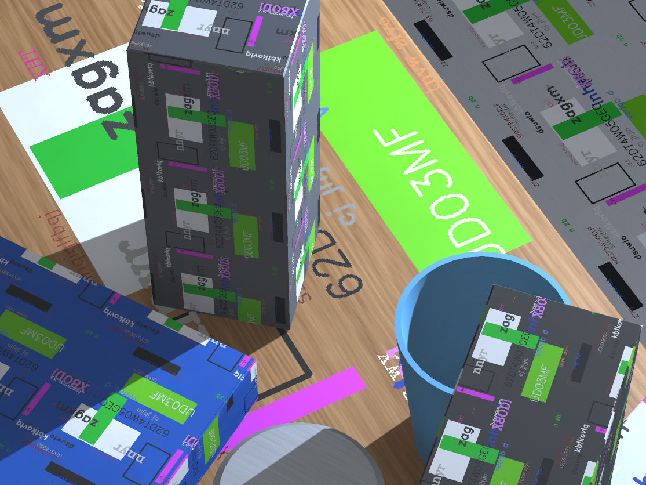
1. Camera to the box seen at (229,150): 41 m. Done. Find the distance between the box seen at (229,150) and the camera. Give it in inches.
I think there's been a mix-up: it looks like 41 in, not 41 m.
